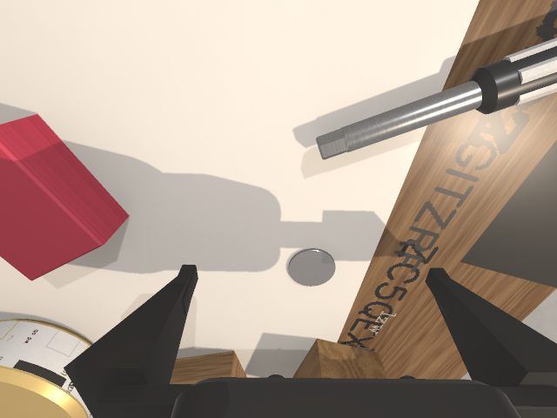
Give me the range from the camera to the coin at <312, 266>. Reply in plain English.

Looks like 14.9 centimetres.

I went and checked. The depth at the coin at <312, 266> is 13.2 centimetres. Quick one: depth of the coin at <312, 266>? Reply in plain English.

The depth is 13.2 centimetres.

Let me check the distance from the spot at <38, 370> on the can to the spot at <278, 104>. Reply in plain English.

16 centimetres

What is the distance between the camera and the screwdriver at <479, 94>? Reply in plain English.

The depth is 8.6 centimetres.

